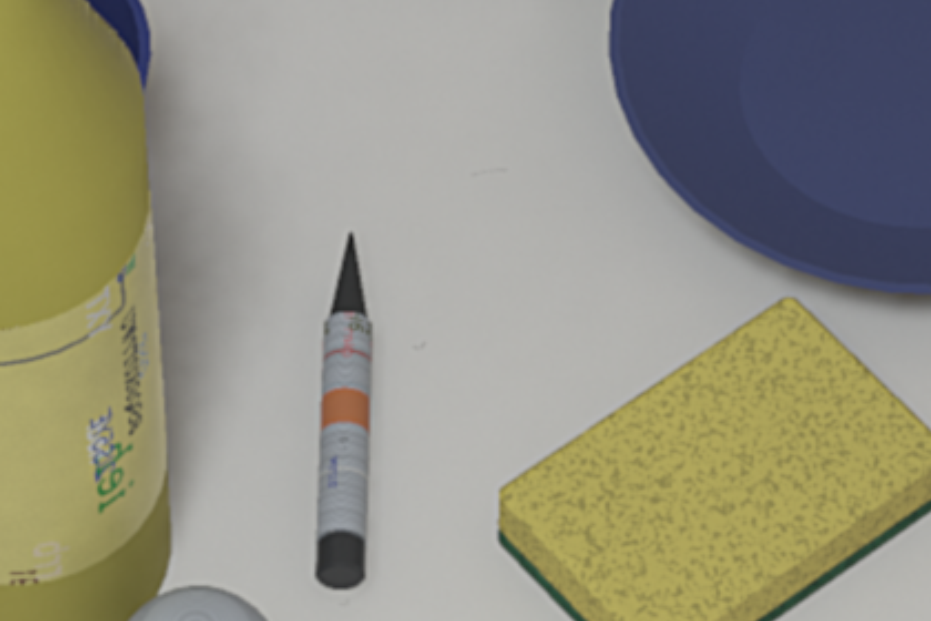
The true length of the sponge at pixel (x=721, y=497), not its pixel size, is 0.1 m.
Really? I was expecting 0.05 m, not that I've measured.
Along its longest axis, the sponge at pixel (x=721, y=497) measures 0.1 m.
